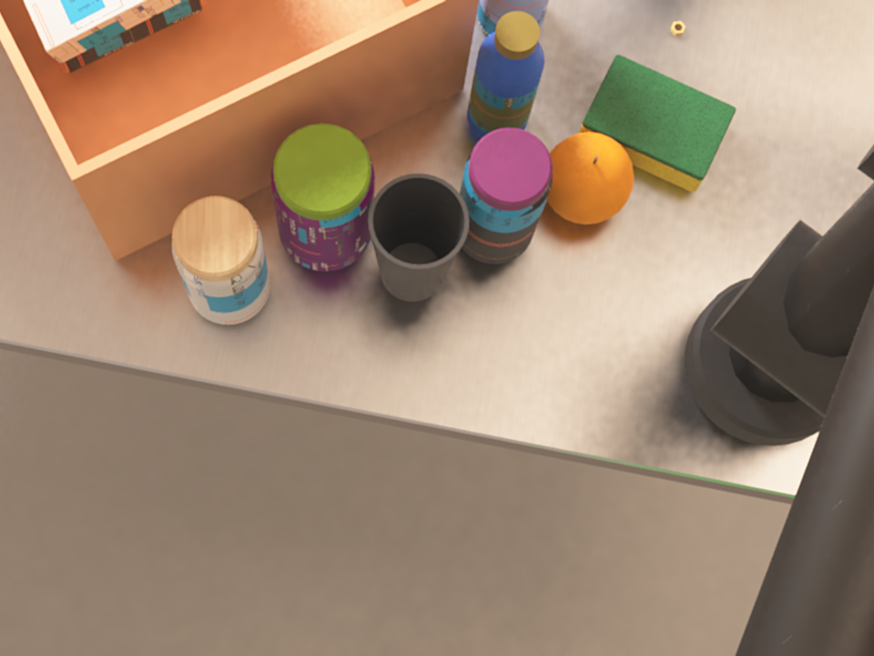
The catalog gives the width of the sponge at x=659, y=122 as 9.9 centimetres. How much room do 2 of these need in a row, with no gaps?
19.8 centimetres
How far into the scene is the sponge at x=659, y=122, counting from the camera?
approx. 107.8 centimetres
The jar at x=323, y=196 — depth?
approx. 96.2 centimetres
